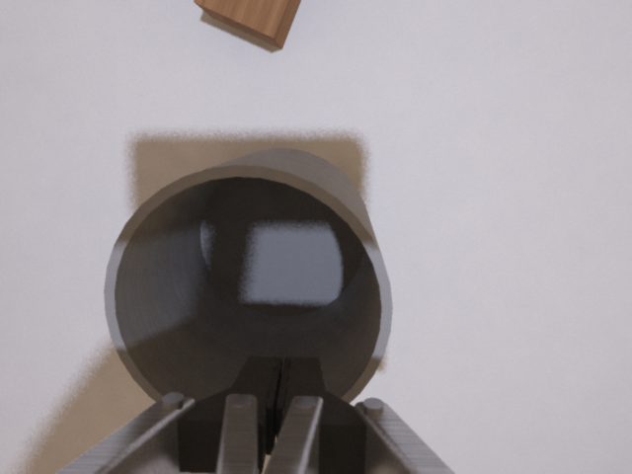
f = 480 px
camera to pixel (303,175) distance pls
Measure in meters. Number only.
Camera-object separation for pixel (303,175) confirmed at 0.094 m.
0.094
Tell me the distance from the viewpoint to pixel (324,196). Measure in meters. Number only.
0.09
